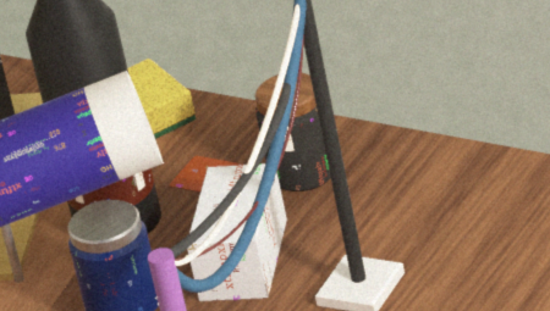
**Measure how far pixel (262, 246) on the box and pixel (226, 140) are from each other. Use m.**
0.27m

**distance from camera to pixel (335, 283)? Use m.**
3.48m

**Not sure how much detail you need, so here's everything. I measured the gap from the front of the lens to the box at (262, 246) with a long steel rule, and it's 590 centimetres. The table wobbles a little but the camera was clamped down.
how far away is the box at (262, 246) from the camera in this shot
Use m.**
5.9m

